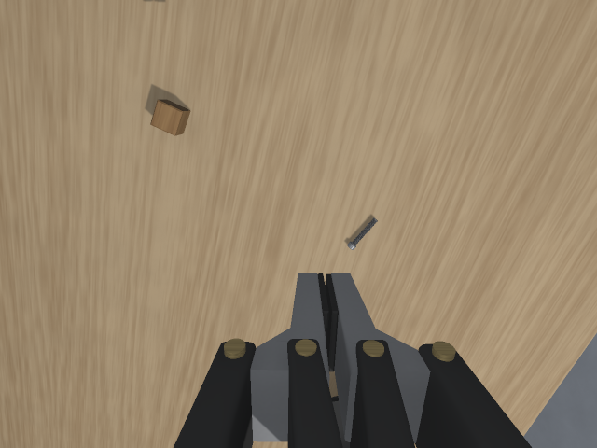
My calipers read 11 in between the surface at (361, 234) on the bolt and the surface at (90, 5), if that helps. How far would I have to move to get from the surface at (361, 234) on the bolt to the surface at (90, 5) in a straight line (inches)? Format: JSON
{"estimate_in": 11}
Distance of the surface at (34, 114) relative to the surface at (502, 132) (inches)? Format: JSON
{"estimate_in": 15.2}
